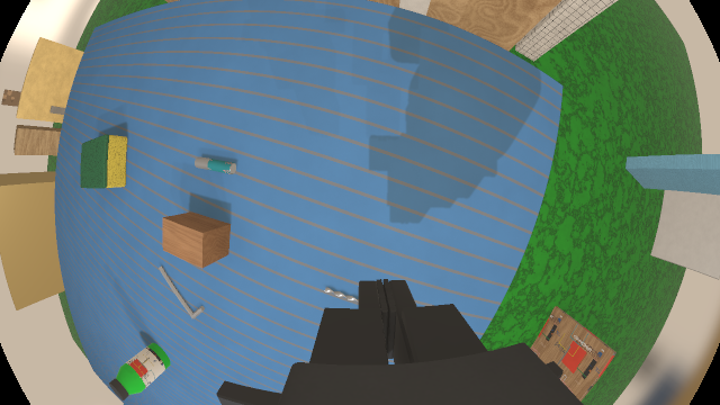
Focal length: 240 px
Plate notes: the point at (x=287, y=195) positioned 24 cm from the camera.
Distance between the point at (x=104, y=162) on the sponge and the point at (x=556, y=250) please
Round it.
204 cm

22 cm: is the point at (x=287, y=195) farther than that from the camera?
yes

